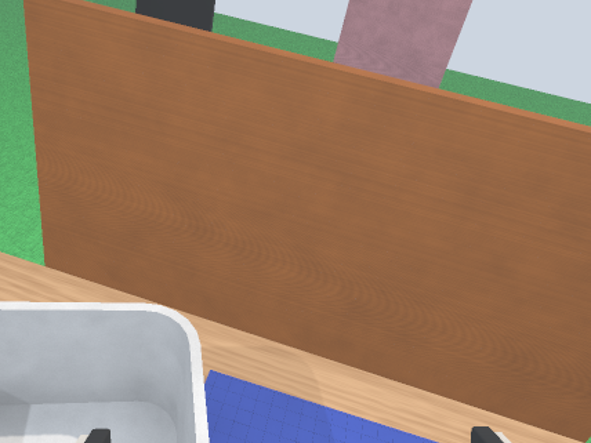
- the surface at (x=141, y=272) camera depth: 72.8 centimeters
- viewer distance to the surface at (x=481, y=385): 71.2 centimeters
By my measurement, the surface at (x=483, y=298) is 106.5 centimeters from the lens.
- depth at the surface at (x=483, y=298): 106.5 centimeters
